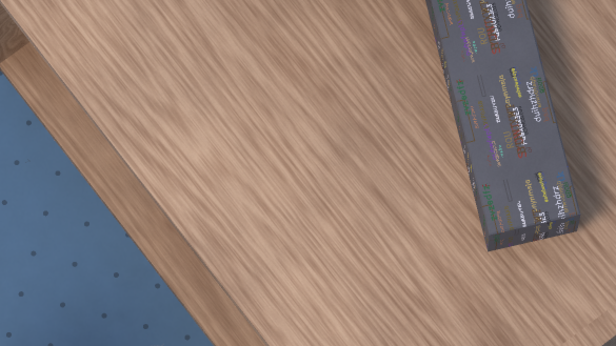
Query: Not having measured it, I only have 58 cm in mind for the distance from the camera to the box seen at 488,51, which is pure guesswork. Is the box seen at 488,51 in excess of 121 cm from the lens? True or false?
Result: true
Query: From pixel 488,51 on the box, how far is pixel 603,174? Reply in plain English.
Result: Close to 9 cm.
